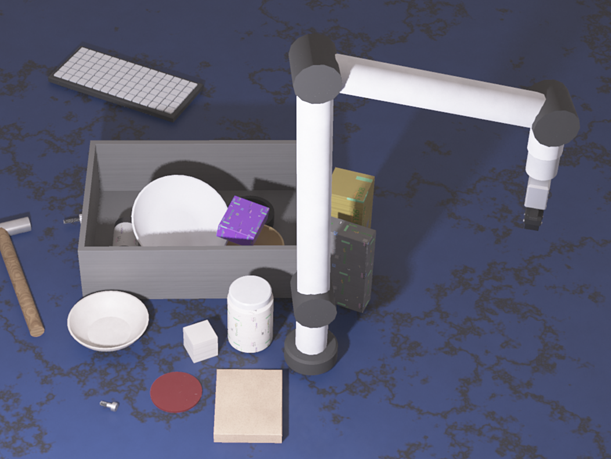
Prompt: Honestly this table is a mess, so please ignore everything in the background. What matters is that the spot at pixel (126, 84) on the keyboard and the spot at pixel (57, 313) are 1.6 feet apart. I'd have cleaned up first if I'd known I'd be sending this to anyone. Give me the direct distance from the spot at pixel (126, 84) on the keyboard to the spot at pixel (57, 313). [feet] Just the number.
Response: 1.6

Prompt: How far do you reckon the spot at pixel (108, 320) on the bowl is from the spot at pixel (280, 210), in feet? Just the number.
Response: 1

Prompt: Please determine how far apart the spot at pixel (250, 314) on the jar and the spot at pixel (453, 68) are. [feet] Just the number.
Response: 2.3

